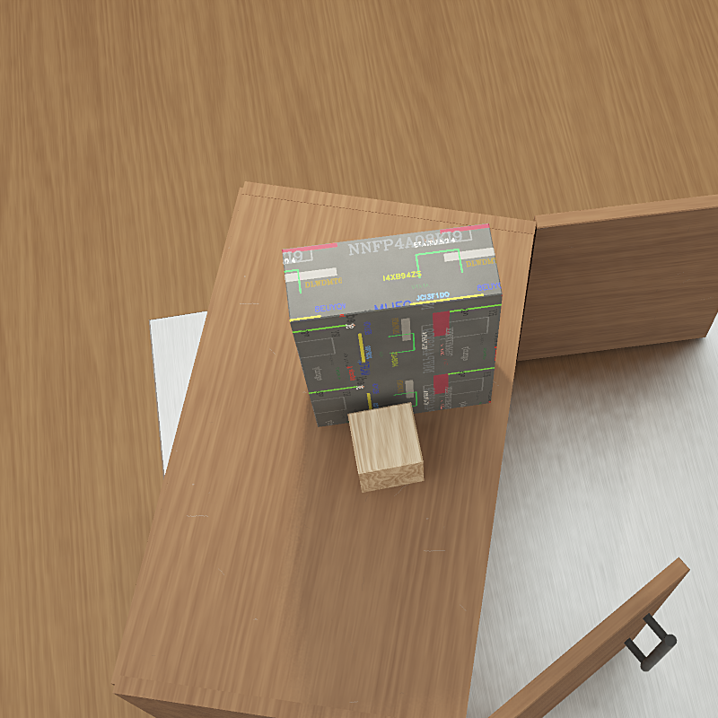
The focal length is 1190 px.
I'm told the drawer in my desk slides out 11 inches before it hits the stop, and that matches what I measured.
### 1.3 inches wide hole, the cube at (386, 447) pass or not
No

